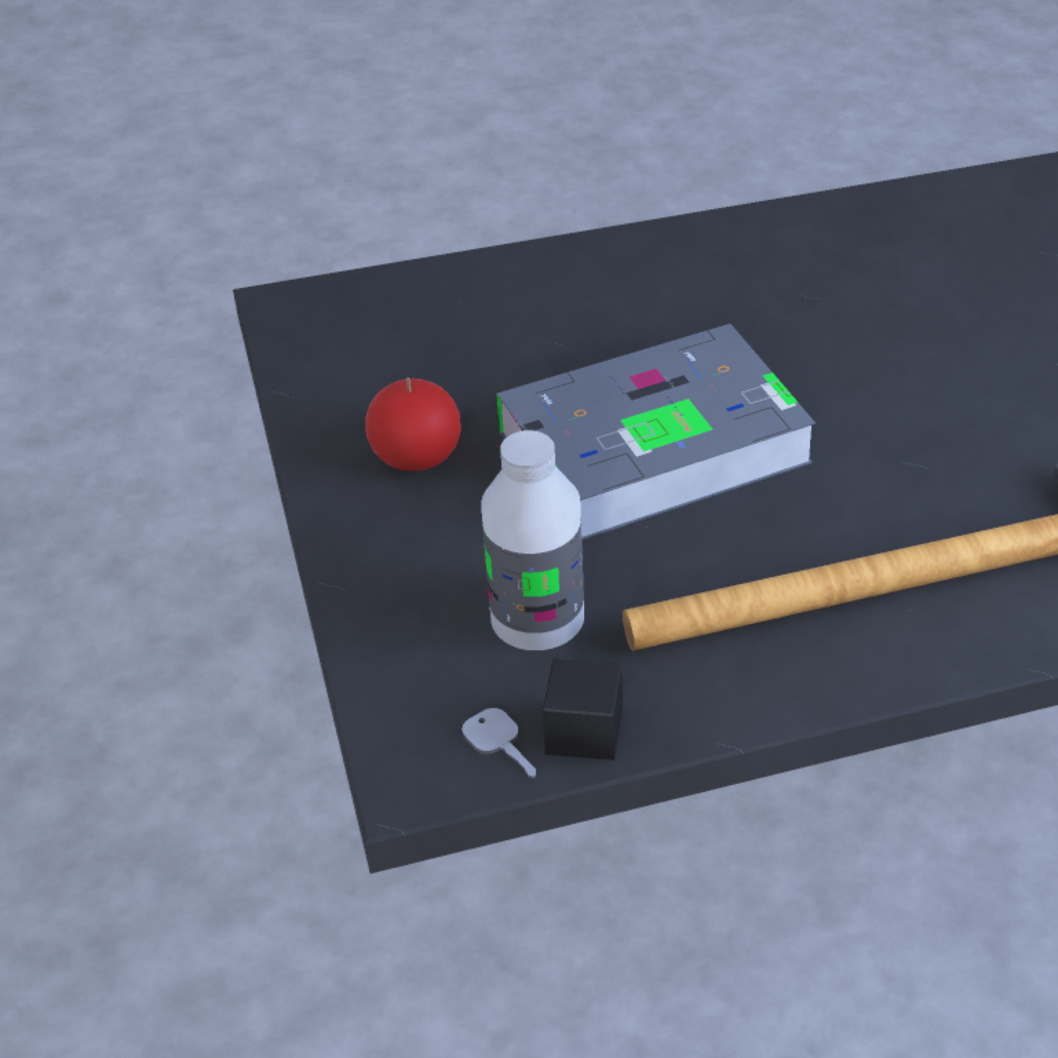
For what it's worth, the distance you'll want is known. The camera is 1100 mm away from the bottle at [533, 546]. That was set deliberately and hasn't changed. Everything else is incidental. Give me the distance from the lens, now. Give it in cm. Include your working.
Distance from the camera = 110.0 cm (from the question)
So the depth is 110.0 cm.
